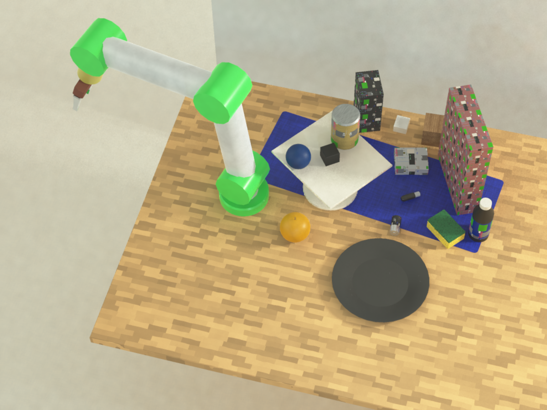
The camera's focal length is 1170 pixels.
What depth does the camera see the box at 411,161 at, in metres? Roughly 3.21 meters.
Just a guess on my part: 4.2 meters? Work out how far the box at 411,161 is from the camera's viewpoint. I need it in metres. Roughly 3.21 meters.
